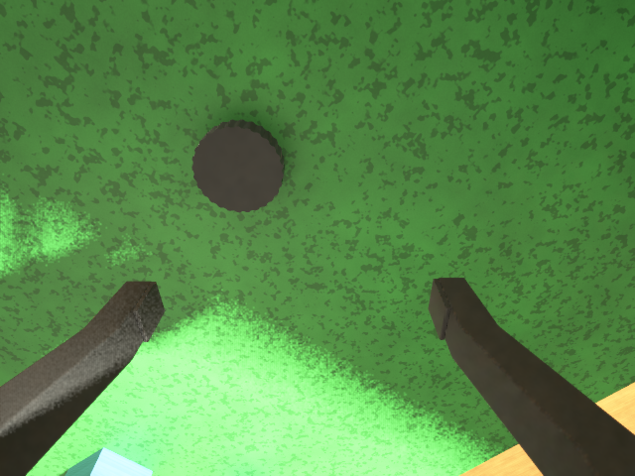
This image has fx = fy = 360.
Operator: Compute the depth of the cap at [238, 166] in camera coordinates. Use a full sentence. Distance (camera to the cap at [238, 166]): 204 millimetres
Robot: The camera is separated from the cap at [238, 166] by 204 millimetres.
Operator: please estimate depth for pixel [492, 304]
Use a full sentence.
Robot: Measured from the camera, pixel [492, 304] is 283 millimetres away.
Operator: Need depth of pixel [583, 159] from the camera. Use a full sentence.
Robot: The distance from the camera to pixel [583, 159] is 223 millimetres.
